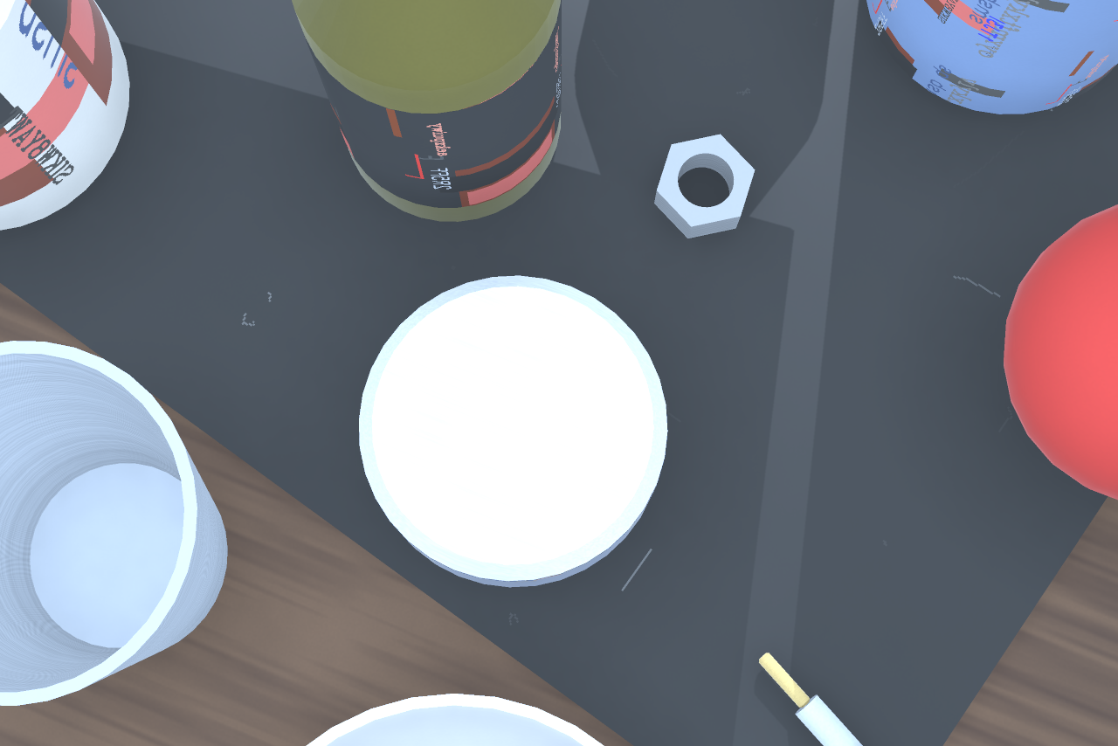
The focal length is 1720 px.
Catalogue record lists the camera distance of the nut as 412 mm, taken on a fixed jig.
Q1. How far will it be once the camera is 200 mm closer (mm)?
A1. 212 mm

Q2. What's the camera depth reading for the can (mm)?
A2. 379 mm

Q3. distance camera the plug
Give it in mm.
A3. 389 mm

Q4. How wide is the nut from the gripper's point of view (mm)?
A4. 21 mm

